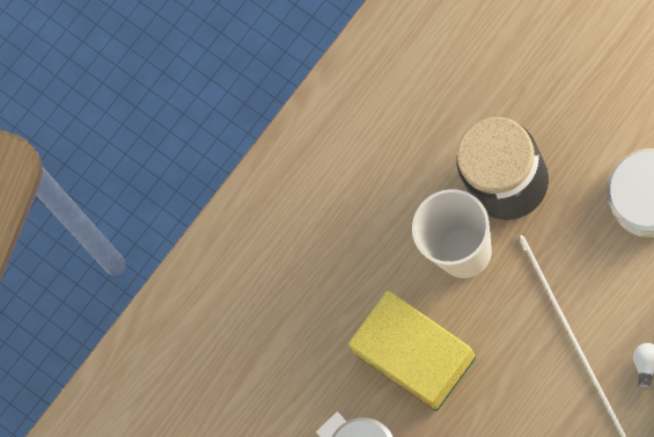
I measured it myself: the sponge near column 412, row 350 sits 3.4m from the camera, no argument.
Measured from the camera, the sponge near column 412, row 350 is 3.4m away.
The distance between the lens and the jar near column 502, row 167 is 3.37m.
